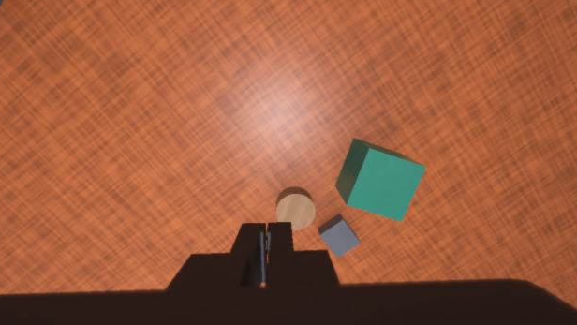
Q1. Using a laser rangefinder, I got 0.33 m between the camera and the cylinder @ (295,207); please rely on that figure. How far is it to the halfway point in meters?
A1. 0.165

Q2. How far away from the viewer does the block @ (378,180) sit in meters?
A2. 0.292

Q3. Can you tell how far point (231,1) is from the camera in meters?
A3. 0.302

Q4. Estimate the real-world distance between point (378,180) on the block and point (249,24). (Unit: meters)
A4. 0.193

